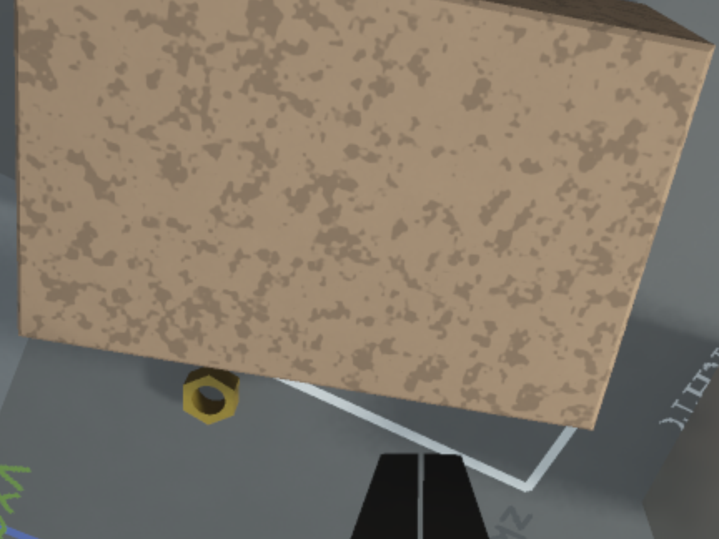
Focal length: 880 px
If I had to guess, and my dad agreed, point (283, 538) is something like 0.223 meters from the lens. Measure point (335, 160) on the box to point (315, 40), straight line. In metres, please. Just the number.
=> 0.015
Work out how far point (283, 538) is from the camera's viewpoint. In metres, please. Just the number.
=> 0.186
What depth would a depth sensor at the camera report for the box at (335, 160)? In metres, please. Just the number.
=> 0.11
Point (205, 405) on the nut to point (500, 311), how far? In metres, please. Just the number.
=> 0.075
